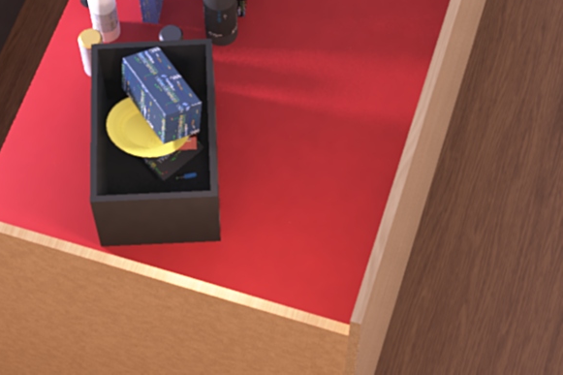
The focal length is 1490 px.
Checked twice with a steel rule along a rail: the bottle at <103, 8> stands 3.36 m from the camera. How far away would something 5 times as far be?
16.8 m.
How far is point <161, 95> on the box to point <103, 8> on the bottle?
0.36 m.
